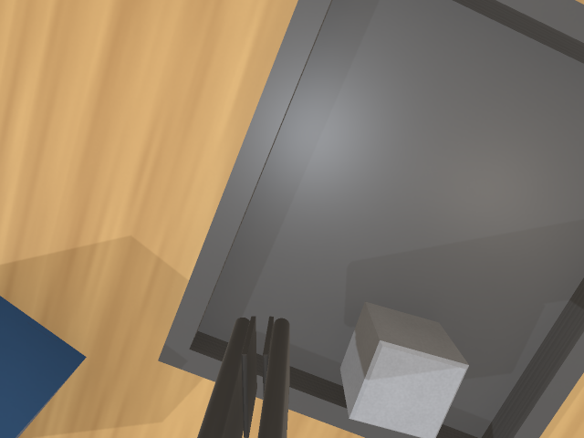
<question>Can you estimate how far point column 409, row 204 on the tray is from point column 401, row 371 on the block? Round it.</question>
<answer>5 centimeters.</answer>
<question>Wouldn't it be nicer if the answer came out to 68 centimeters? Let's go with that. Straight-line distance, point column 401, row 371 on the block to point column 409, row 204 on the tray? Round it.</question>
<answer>5 centimeters.</answer>
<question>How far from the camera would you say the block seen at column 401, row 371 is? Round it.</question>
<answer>11 centimeters.</answer>
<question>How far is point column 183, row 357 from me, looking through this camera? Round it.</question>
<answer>12 centimeters.</answer>
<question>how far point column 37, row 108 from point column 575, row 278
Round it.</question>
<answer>17 centimeters.</answer>
